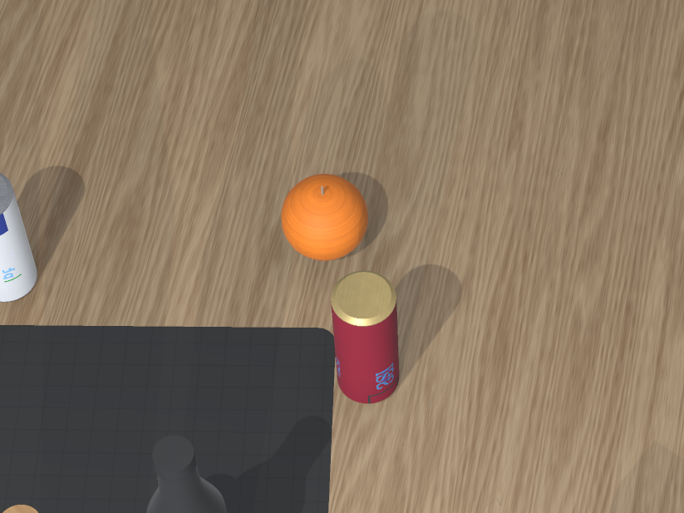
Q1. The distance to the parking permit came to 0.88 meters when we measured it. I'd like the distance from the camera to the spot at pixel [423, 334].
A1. That's 1.84 meters.

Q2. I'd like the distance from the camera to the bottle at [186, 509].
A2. I'd say 1.56 meters.

